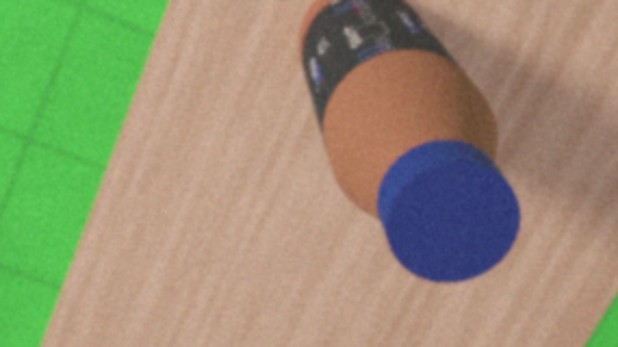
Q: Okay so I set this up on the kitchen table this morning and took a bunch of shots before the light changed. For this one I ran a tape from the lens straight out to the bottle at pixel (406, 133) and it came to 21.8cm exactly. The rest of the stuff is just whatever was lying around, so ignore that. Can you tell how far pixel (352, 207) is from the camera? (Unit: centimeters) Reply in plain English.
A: Relative to the camera, pixel (352, 207) sits at a depth of 36.4cm.
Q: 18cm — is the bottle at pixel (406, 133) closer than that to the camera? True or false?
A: false
